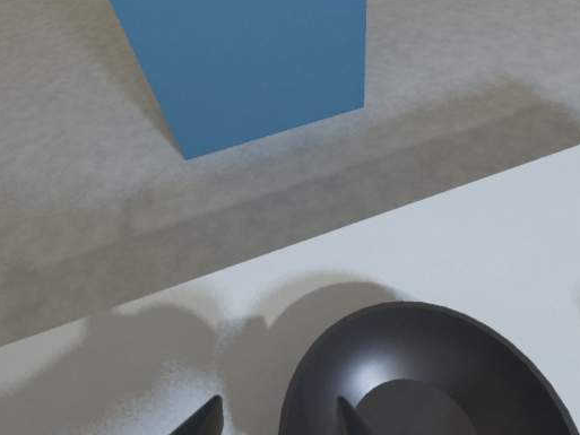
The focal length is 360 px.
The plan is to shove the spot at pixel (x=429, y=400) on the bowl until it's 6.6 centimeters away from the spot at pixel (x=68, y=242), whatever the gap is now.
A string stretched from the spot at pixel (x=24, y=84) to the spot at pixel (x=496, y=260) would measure 236.5 centimeters.
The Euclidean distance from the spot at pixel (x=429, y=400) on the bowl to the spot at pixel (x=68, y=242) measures 123.6 centimeters.
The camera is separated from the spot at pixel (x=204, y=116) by 121.8 centimeters.
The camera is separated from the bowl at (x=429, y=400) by 16.7 centimeters.
